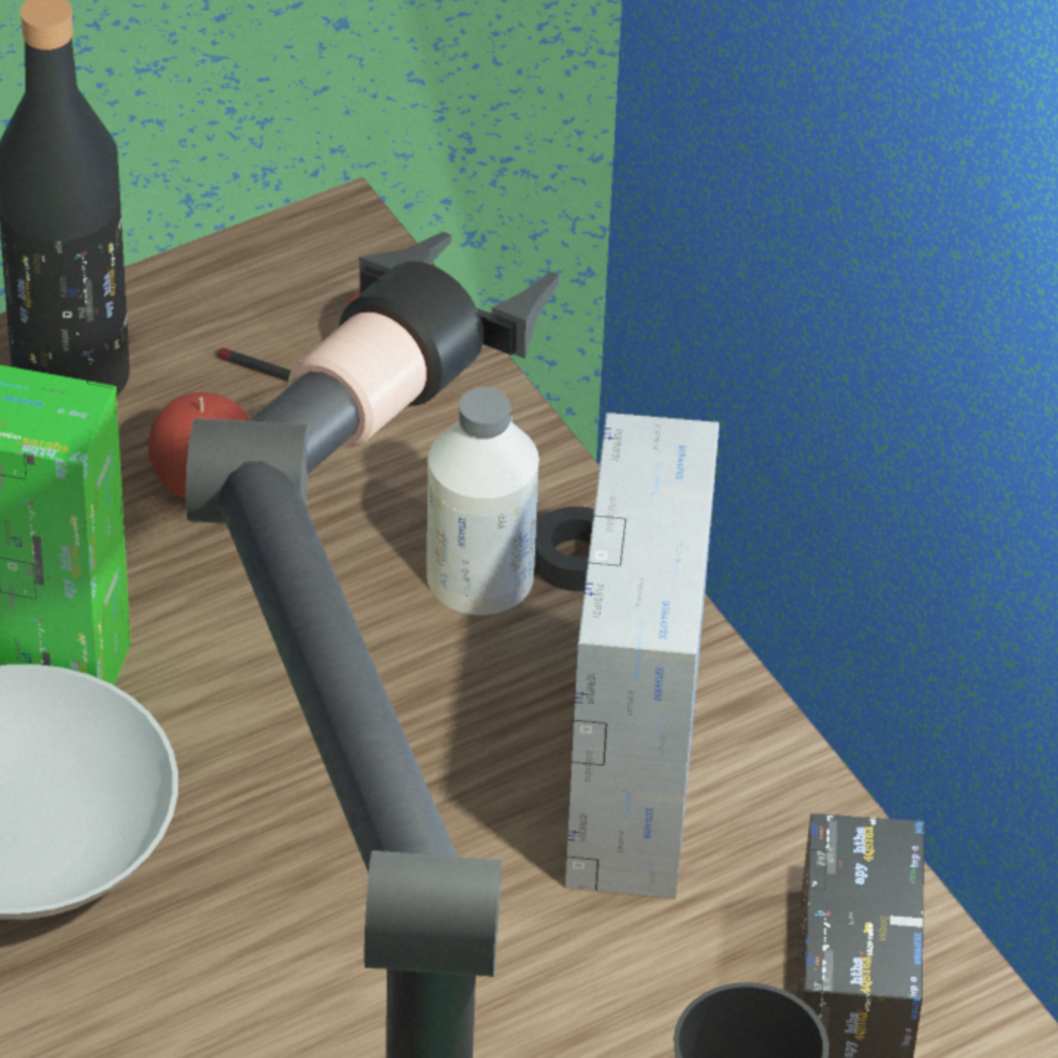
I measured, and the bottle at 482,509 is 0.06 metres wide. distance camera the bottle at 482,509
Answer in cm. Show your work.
Real span ~ 6.0 cm (given)
Edge pixels: (427, 500), (535, 501)
Span in the image = sqrt((535 - 427)**2 + (501 - 500)**2) = 108 px
Focal length ~ 4400 px
Depth = focal length * real span / span in the image = 4400 * 6.0 / 108 = 244.4 cm
